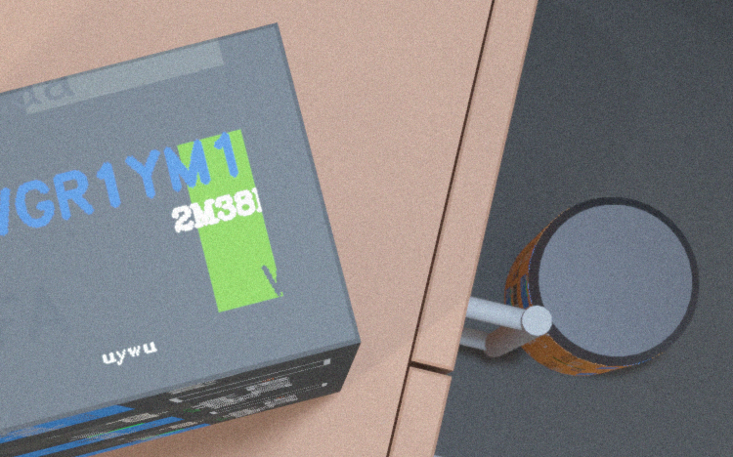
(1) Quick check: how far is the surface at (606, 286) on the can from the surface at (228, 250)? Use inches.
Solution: 19.2 inches
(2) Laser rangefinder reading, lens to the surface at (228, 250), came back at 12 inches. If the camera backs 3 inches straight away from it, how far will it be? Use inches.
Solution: 15 inches
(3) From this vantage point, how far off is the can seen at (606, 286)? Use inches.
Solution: 30.6 inches
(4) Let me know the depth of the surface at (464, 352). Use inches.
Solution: 34.7 inches
